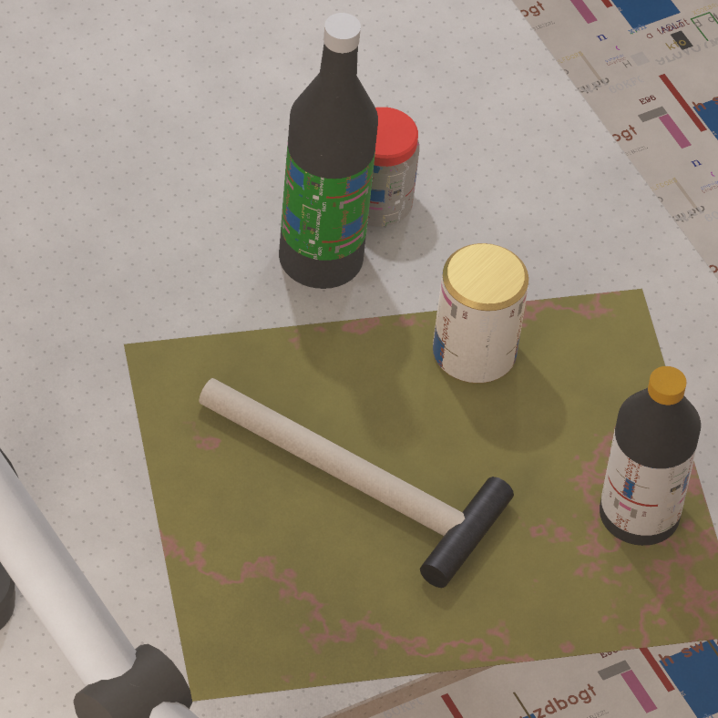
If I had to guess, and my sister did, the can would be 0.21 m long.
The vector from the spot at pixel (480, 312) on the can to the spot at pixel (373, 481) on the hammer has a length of 0.17 m.
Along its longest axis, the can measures 0.13 m.
